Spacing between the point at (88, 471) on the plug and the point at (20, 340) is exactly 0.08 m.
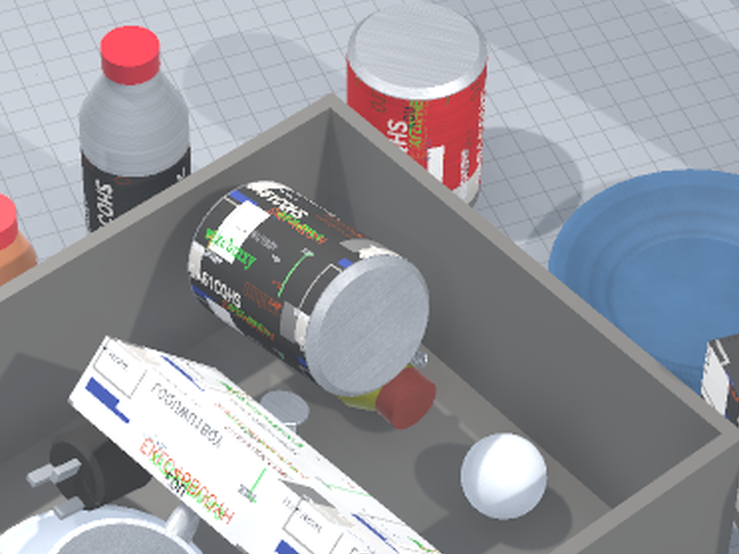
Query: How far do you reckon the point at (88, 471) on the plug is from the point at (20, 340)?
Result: 0.08 m
